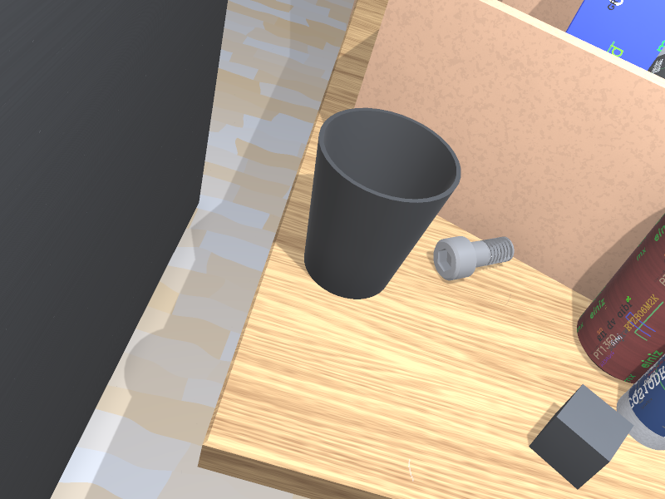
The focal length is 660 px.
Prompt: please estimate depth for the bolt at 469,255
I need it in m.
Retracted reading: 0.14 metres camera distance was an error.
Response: Around 0.471m.

